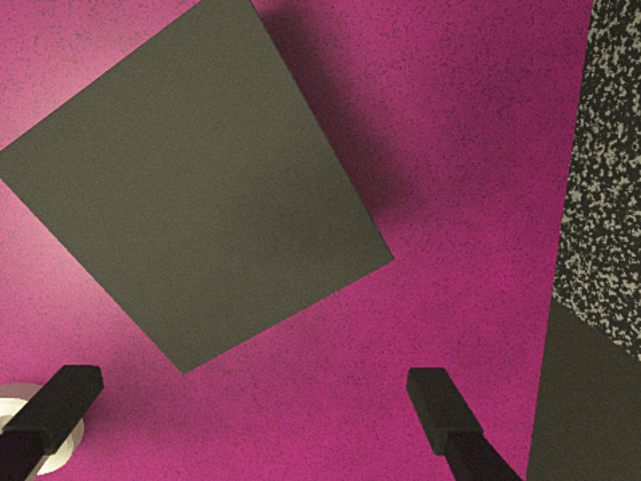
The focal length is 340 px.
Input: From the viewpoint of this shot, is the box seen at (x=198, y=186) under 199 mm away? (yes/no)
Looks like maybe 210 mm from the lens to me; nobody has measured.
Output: Yes
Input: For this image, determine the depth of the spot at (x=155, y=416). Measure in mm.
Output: 305 mm
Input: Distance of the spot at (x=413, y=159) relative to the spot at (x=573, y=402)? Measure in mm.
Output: 1706 mm
